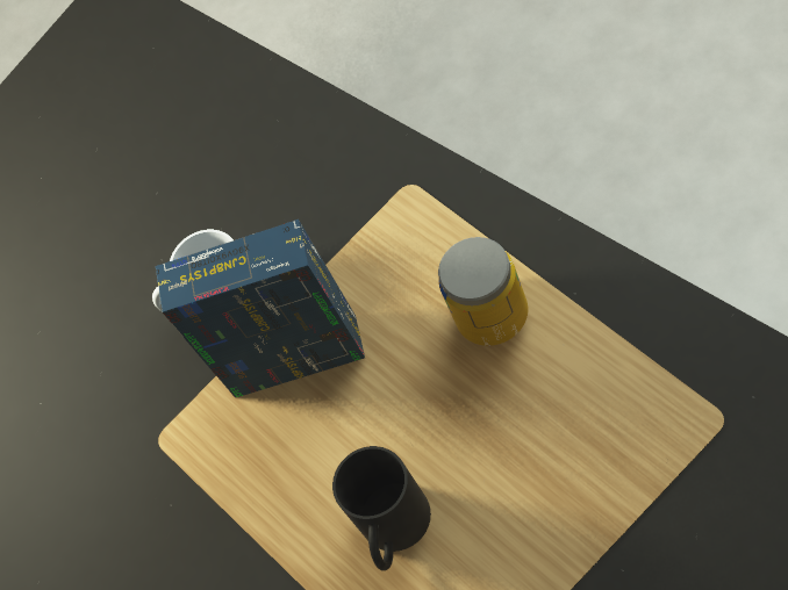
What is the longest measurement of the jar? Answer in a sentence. The overall length of the jar works out to 0.4 feet.
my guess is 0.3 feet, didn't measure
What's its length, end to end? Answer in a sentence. The longest visible dimension of the jar is 0.4 feet.
